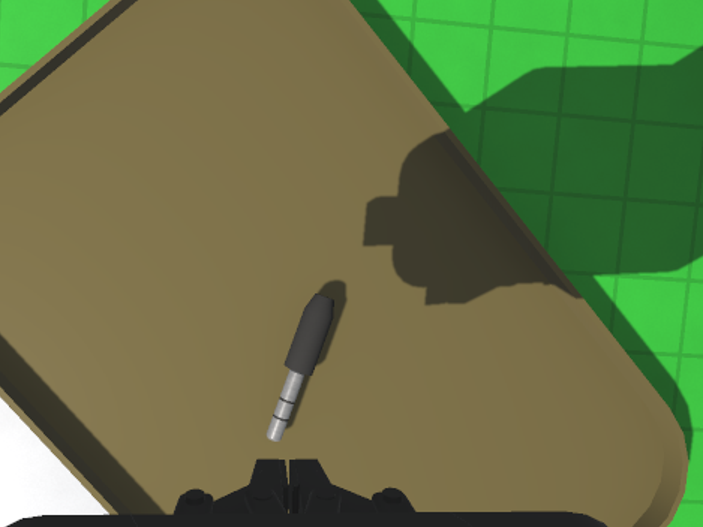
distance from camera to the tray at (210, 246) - 9.8 inches.
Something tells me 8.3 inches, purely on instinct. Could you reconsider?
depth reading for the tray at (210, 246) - 9.8 inches.
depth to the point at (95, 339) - 9.4 inches.
